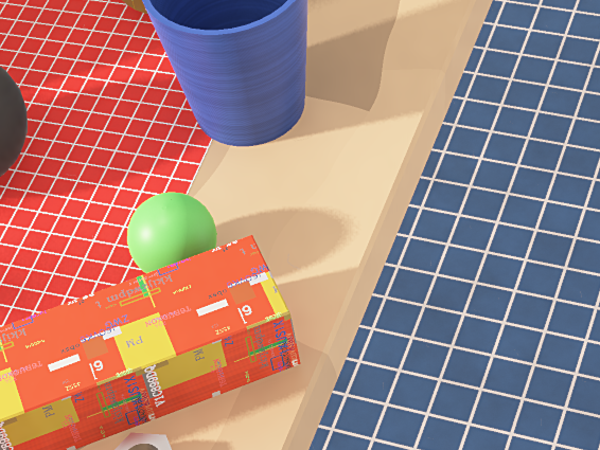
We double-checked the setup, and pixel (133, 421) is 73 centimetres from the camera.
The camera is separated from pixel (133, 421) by 73 centimetres.
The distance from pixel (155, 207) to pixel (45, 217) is 9 centimetres.
